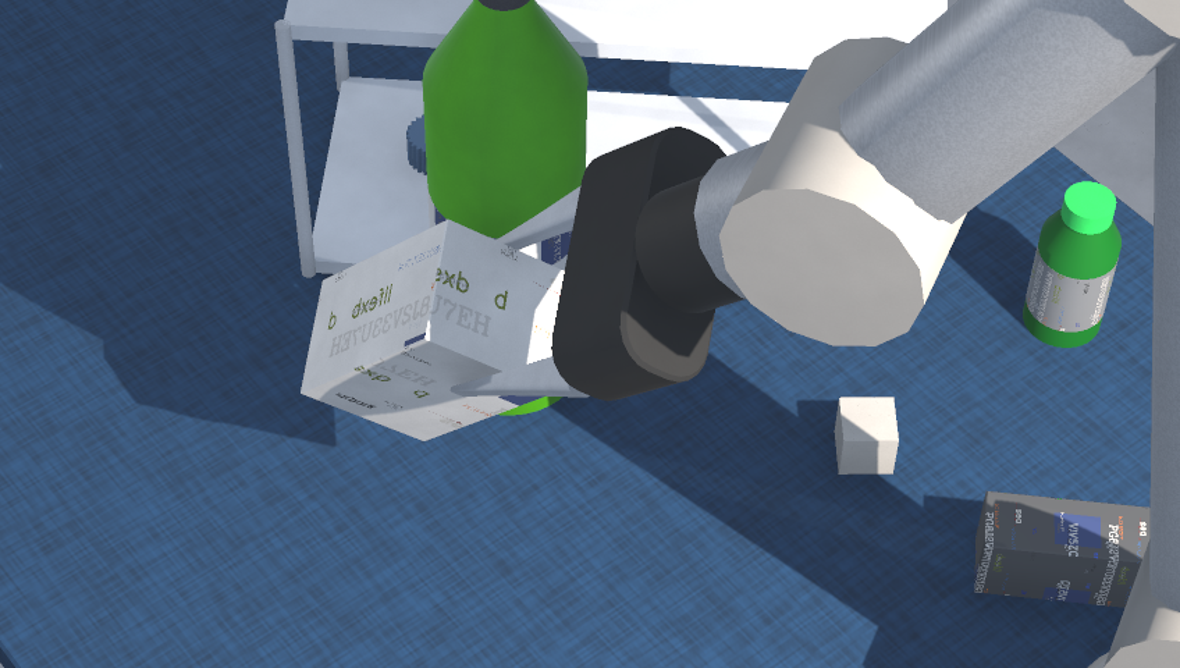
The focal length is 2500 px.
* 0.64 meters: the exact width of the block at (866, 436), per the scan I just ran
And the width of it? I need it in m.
Roughly 0.04 meters. The 0.64 meters figure must have the wrong number or unit.

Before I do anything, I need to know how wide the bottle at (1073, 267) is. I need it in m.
Roughly 0.05 meters.

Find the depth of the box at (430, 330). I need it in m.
Roughly 1.25 meters.

